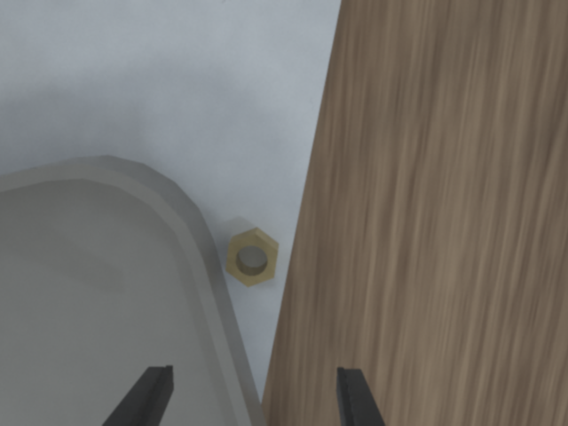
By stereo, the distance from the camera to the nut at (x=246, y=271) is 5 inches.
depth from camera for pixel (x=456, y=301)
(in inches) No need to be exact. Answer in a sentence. The depth is 5 inches.
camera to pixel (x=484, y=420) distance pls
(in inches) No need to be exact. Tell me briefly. 6 inches from the camera.
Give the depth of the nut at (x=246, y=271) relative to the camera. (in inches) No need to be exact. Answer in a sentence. The depth is 5 inches.
